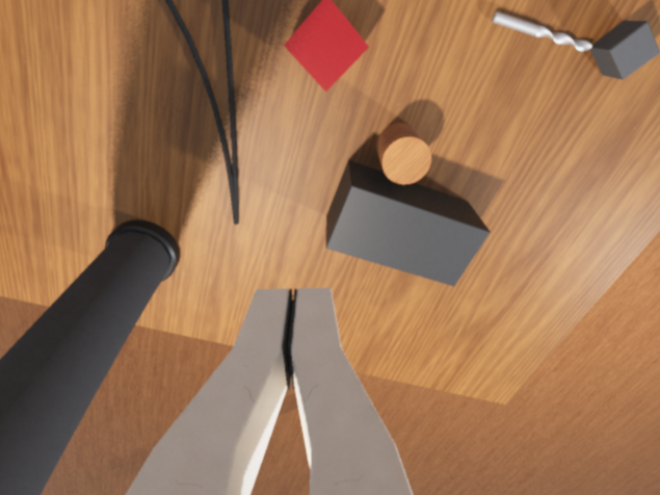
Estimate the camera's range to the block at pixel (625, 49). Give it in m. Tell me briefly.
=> The depth of the block at pixel (625, 49) is 0.352 m.
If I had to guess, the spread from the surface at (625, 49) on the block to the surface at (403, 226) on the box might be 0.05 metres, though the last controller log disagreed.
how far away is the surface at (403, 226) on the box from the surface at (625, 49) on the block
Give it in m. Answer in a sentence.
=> Going straight from the surface at (625, 49) on the block to the surface at (403, 226) on the box covers 0.26 m.
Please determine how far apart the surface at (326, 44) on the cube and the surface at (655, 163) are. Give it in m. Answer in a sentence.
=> The direct distance between the surface at (326, 44) on the cube and the surface at (655, 163) works out to 0.412 m.
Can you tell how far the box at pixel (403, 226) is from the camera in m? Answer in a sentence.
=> The distance from the camera to the box at pixel (403, 226) is 0.4 m.
